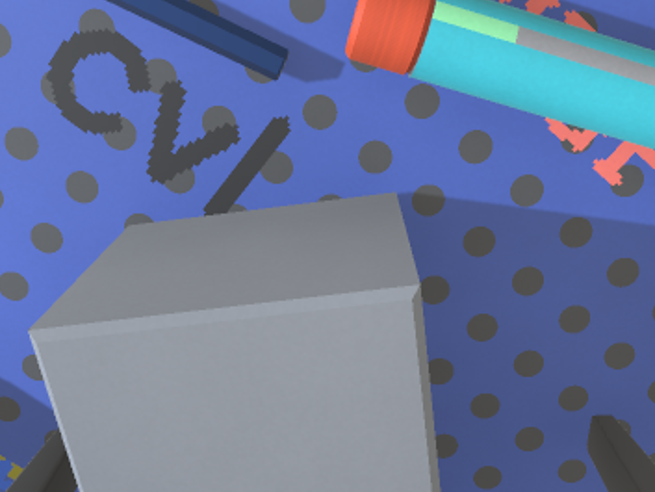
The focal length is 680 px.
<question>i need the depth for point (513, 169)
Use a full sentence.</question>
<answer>The distance between the lens and point (513, 169) is 4.9 inches.</answer>
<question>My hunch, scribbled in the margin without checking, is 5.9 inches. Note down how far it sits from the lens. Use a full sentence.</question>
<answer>Point (513, 169) has a depth from the camera of 4.9 inches.</answer>
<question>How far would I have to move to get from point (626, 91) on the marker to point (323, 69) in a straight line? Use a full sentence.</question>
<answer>The Euclidean distance from point (626, 91) on the marker to point (323, 69) measures 2 inches.</answer>
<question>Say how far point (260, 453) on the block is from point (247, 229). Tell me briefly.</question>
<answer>Straight-line distance, point (260, 453) on the block to point (247, 229): 1.6 inches.</answer>
